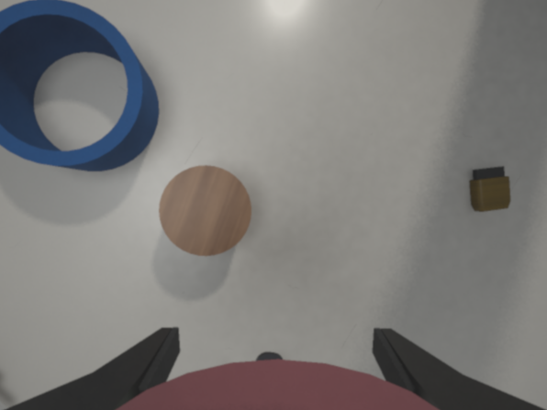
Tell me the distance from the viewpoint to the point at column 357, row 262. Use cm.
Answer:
26
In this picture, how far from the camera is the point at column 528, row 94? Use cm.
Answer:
27.9
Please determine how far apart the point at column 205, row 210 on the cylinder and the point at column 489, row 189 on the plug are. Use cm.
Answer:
23.2
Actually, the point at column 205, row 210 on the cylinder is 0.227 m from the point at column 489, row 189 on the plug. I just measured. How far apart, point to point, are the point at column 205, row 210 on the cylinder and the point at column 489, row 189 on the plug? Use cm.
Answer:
22.7
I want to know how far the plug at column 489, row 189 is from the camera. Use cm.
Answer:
25.6
